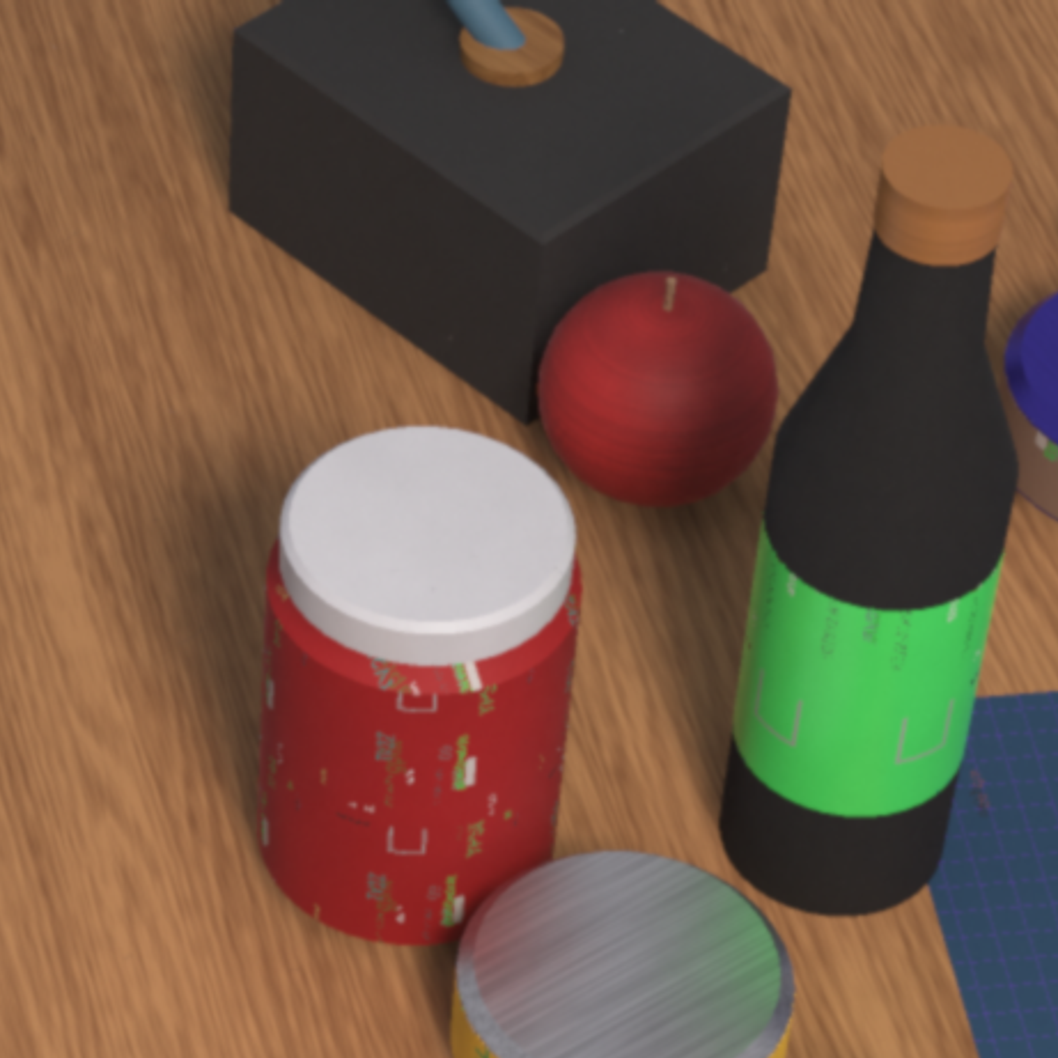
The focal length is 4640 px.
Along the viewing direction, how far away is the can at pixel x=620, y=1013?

~1.157 m

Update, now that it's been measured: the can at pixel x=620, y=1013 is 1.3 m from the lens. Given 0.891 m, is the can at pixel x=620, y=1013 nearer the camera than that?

no

